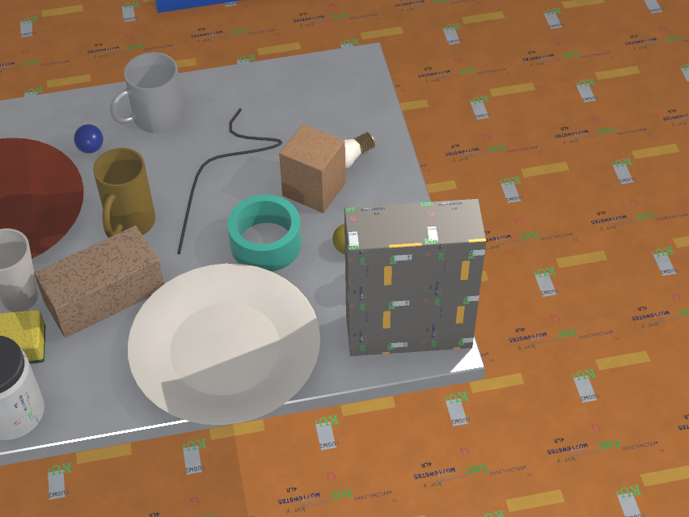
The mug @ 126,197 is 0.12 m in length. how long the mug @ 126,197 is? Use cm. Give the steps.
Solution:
True size = 12.0 cm (as stated)
So the length is 12.0 cm.
